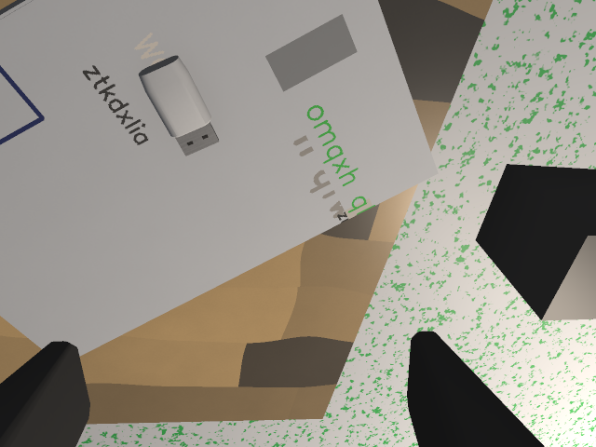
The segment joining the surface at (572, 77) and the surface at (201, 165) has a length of 181 millimeters.
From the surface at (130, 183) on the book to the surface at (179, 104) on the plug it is 42 millimeters.
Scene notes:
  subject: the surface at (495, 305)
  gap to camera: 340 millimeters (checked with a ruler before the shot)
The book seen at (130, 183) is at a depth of 214 millimeters.
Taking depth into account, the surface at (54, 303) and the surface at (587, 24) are 273 millimeters apart.
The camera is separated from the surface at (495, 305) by 340 millimeters.
